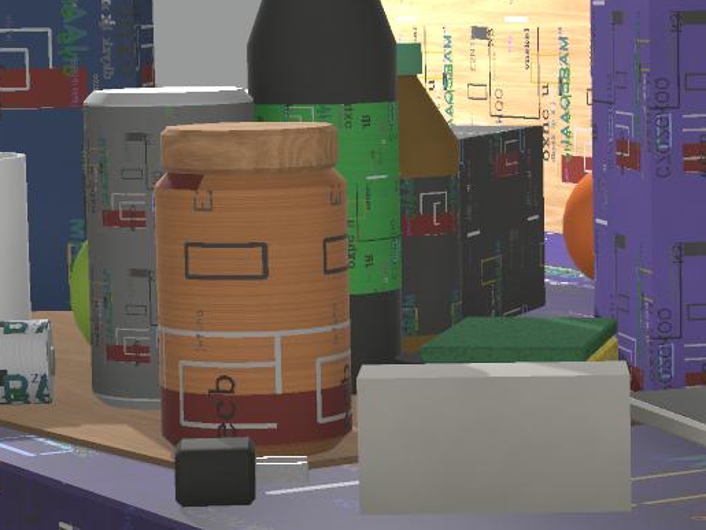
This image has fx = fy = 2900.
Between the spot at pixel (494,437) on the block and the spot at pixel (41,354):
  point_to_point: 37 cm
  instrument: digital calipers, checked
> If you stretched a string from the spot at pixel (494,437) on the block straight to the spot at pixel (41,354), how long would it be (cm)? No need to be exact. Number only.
37
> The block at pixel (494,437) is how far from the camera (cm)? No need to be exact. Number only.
118
